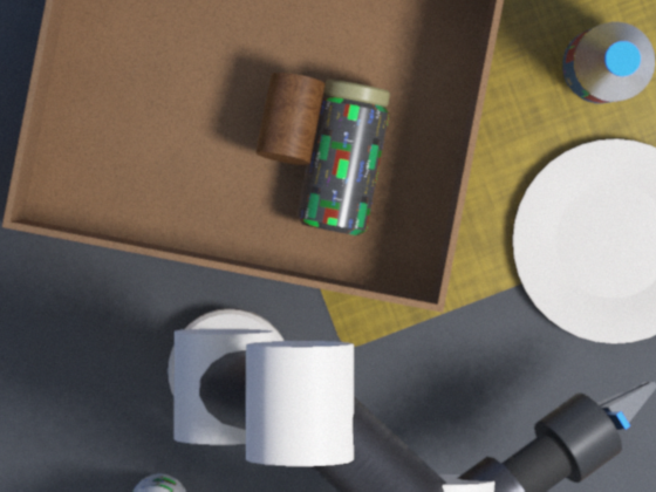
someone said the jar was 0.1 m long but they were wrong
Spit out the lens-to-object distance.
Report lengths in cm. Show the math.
True size ~ 13.4 cm
Edges: (330, 229), (358, 84)
Apparent size = sqrt((358 - 330)**2 + (229 - 84)**2) = 148 px
Focal length ~ 2870 px
Depth = focal length * true size / apparent size = 2870 * 13.4 / 148 = 259.9 cm
